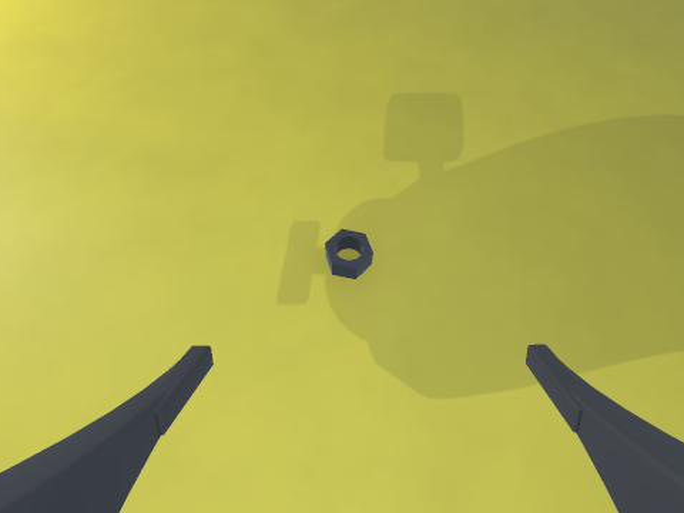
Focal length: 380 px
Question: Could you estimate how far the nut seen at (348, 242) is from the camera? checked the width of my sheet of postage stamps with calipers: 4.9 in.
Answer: roughly 9.3 in

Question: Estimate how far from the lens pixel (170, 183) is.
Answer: roughly 10.6 in

